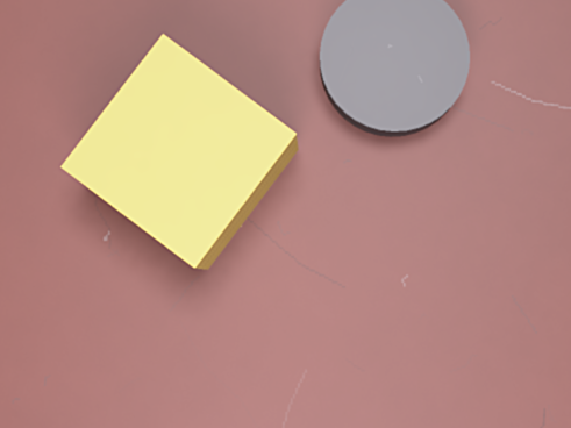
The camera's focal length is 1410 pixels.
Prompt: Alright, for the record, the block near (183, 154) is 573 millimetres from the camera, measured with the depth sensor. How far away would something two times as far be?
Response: 1146 millimetres.

